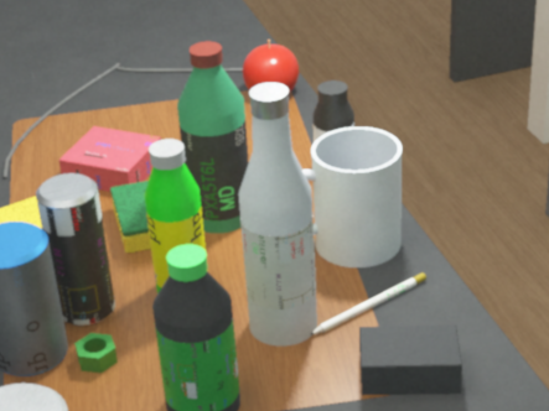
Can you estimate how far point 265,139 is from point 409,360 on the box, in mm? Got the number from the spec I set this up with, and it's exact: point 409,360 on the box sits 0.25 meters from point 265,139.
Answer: 250 millimeters
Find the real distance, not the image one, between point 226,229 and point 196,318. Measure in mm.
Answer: 350 millimeters
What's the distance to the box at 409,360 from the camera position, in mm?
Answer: 1179 millimeters
